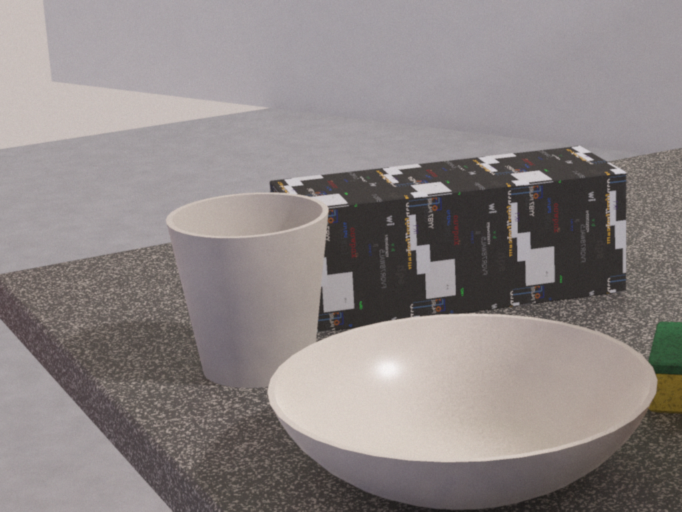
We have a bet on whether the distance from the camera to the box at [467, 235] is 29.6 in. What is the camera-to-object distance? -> 35.3 in.
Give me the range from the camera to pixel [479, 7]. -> 191.9 in.
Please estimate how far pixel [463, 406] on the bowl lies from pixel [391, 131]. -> 172.1 in.
